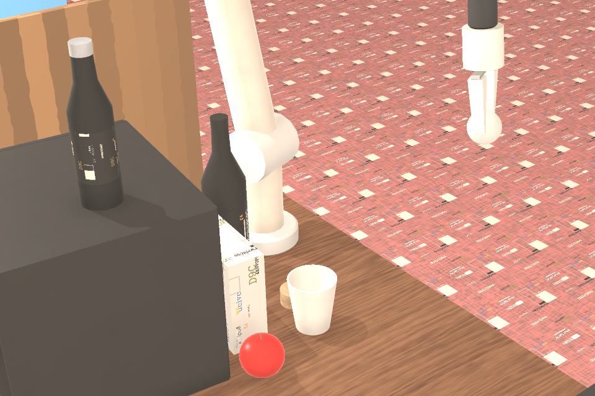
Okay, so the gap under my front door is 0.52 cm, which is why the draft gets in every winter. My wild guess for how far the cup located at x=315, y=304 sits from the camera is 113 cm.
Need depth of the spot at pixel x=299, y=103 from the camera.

Along the camera's viewing axis, the spot at pixel x=299, y=103 is 391.2 cm out.

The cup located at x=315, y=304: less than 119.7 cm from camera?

No

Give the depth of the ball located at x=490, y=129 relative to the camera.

The distance from the camera to the ball located at x=490, y=129 is 136.4 cm.

